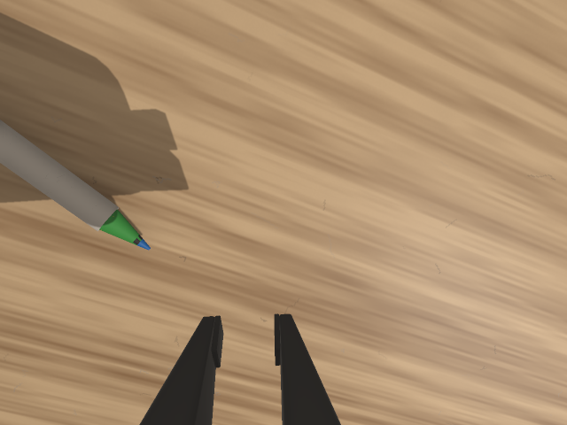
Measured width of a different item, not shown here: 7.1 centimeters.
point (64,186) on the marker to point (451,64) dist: 19 centimeters
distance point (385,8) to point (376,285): 14 centimeters
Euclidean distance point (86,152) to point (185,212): 5 centimeters
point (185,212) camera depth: 19 centimeters
